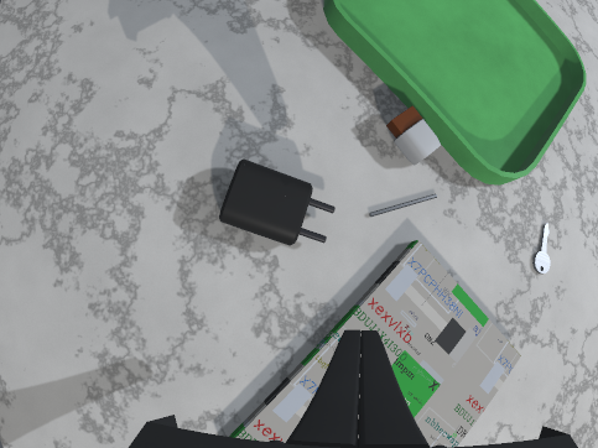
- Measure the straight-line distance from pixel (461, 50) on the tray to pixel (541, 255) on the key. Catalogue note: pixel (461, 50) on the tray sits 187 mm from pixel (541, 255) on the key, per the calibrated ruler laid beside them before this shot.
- 187 mm
